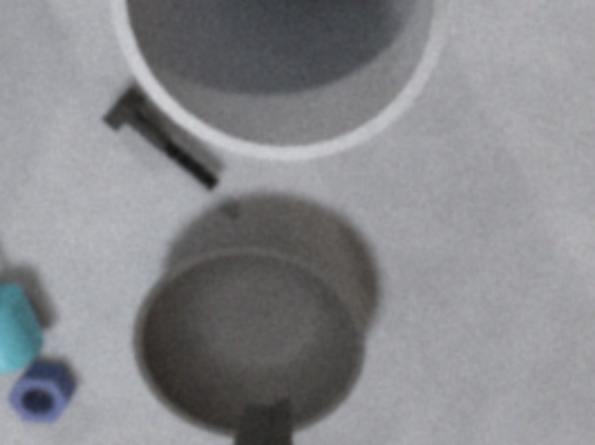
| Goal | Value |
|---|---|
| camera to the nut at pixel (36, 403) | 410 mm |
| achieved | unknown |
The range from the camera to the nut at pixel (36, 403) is 331 mm.
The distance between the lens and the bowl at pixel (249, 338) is 315 mm.
